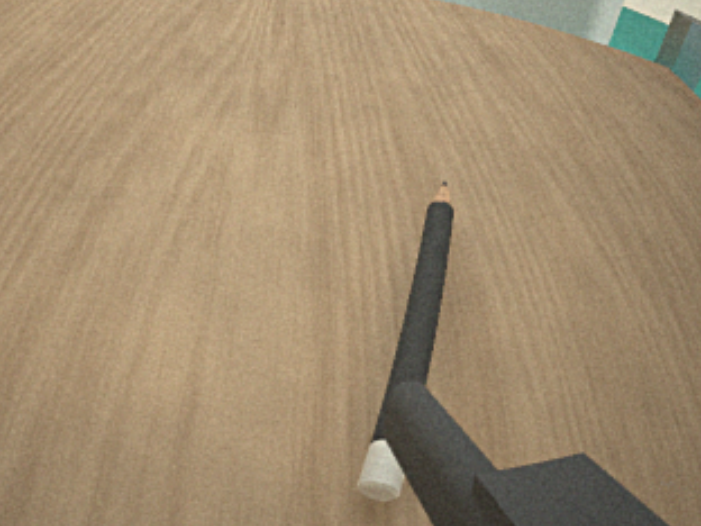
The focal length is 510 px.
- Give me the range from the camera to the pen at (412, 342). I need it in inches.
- About 5.8 inches
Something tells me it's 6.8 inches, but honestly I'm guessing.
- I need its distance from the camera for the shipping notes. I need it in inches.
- About 5.8 inches
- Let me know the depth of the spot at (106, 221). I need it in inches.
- About 6.5 inches
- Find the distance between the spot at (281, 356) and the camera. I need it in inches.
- About 5.7 inches
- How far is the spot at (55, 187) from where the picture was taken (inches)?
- About 6.7 inches
